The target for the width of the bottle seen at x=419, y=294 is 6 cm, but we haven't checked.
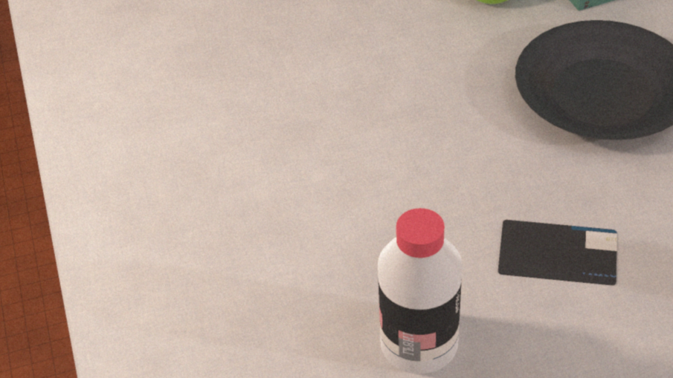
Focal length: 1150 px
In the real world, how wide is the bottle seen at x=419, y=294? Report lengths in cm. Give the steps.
Depth: about 73.2 cm
Endpoints: (378, 290), (460, 290)
Apparent size = 460 - 378 = 82 px
Physical size = depth * apparent size / focal length = 73.2 * 82 / 1150 = 5.2 cm
